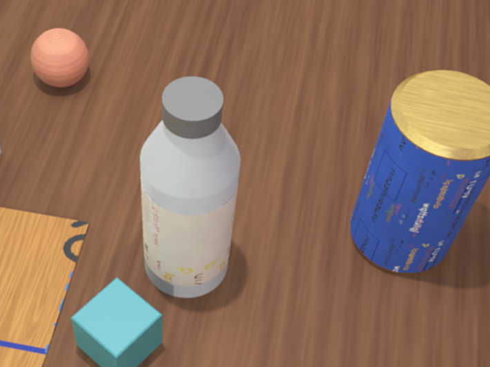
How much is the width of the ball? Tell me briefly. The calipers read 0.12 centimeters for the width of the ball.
I think there's been a mix-up: it looks like 4 centimeters, not 0.12 centimeters.
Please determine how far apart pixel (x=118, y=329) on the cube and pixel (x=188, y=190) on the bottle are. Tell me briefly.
I get 9 centimeters.
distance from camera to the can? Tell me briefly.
41 centimeters, roughly.
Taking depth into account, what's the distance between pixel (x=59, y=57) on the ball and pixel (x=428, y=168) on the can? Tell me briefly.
The distance is about 28 centimeters.
